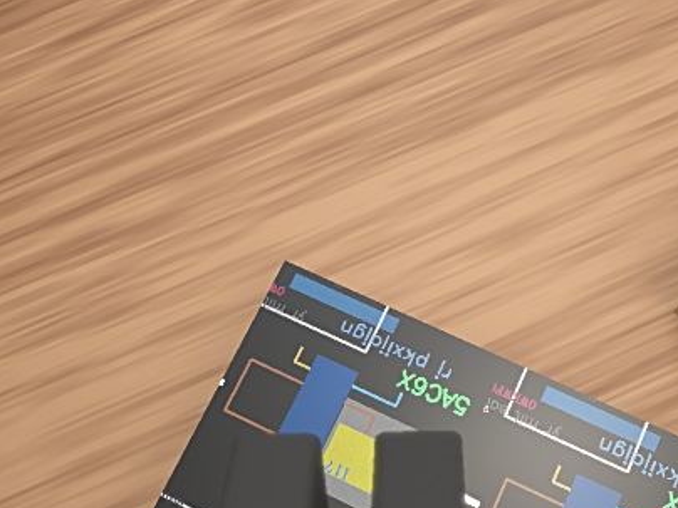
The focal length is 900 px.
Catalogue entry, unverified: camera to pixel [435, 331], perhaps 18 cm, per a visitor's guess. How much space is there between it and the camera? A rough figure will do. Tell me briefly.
Pixel [435, 331] has a depth from the camera of 26 cm.
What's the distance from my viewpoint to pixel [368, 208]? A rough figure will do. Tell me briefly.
Relative to the camera, pixel [368, 208] sits at a depth of 30 cm.
